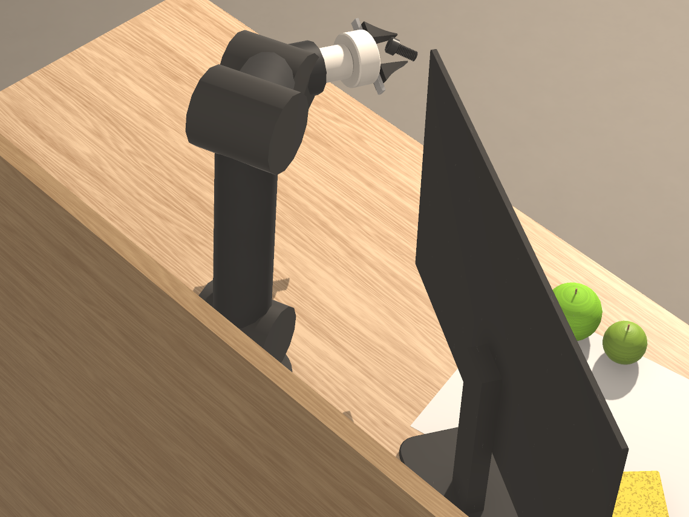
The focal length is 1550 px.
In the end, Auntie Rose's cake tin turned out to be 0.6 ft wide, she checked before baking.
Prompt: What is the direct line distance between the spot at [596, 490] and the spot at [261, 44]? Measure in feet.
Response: 2.9

